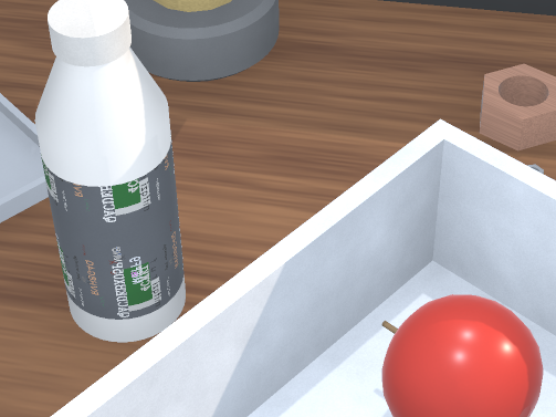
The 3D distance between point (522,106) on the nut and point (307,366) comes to 183 mm.
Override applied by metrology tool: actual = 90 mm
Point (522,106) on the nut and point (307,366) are 90 mm apart.
